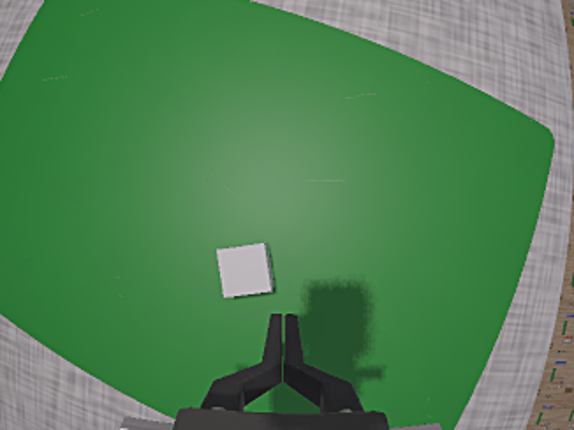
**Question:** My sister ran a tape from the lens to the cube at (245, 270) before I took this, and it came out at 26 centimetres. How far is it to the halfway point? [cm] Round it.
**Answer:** That would be 13 centimetres.

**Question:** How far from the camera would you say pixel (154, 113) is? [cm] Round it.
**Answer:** It's 30 centimetres away.

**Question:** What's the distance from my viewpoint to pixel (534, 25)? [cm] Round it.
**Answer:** 30 centimetres.

